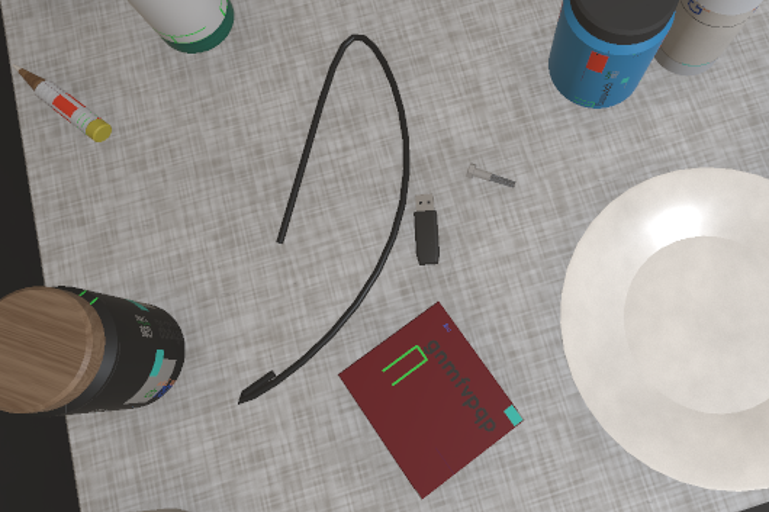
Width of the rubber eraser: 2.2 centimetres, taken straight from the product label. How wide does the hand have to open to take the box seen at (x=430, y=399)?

7.3 centimetres

